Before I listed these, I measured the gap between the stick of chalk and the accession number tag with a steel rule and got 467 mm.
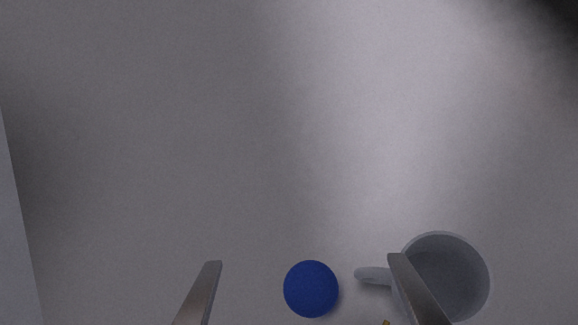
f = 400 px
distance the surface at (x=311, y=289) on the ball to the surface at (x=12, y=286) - 1269 mm
